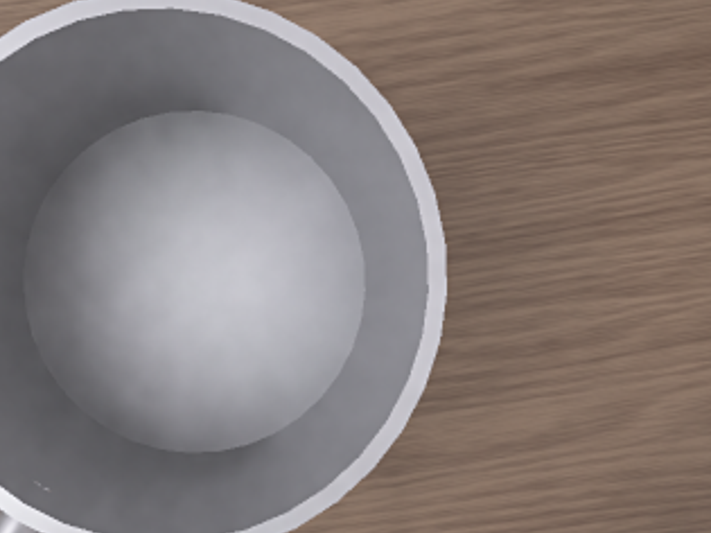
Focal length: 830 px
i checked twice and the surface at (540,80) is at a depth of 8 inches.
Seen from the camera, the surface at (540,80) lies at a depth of 8 inches.
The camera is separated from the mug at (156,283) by 7 inches.
